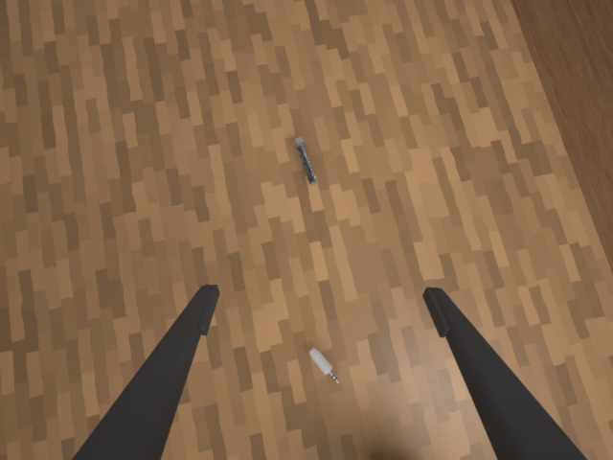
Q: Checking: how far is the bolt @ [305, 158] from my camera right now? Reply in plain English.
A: About 259mm.
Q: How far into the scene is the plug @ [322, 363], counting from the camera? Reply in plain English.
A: 234mm or so.
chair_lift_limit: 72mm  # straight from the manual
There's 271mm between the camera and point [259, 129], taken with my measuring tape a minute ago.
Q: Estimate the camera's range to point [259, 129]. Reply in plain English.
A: It's 271mm.
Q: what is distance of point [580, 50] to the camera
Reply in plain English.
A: 1346mm.
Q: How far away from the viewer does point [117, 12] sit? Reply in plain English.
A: The depth is 283mm.
